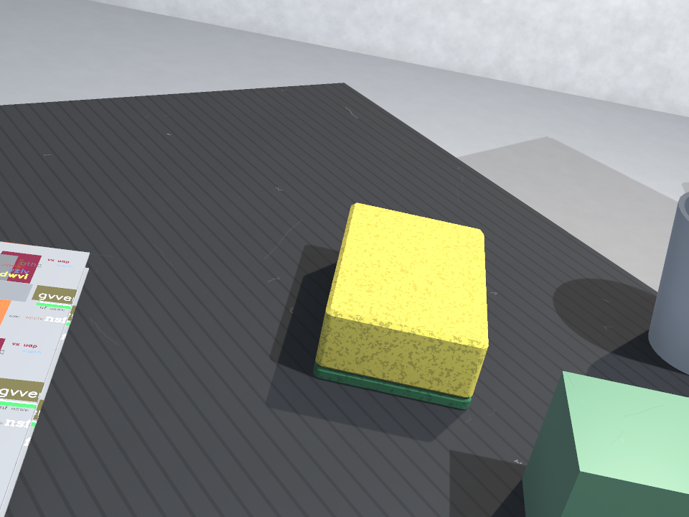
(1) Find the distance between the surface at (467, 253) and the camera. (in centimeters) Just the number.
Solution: 47.3
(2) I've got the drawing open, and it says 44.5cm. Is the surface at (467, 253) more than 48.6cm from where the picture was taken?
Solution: No.
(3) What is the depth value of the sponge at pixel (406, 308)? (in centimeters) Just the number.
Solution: 39.3
